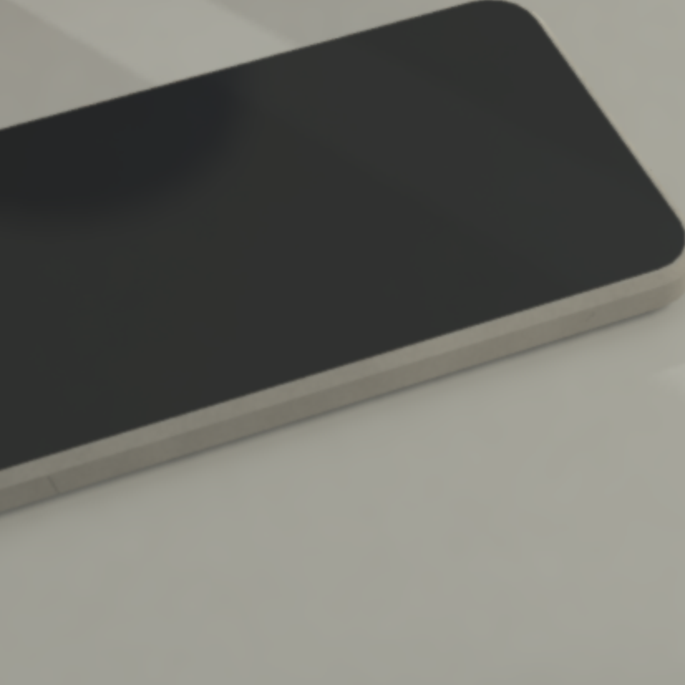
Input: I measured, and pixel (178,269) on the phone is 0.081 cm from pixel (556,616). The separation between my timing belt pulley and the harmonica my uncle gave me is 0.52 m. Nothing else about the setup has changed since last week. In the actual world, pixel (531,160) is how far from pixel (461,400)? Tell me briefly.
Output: Roughly 0.046 m in a straight line.
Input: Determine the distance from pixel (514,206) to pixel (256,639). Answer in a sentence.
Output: They're about 0.088 m apart.
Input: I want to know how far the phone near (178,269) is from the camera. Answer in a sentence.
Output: The camera is 0.485 m from the phone near (178,269).
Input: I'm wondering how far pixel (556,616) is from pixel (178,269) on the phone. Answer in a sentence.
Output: That 0.081 cm doesn't fit this picture. I'd estimate 0.081 m.
